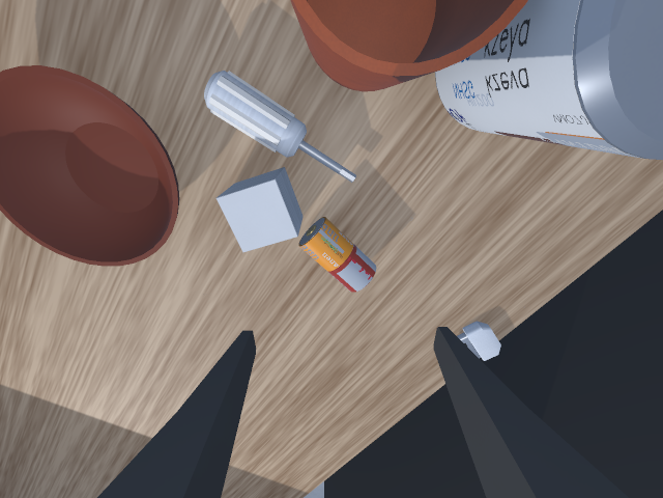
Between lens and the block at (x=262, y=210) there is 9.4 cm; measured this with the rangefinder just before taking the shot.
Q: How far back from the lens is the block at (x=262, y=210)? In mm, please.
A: 94 millimetres
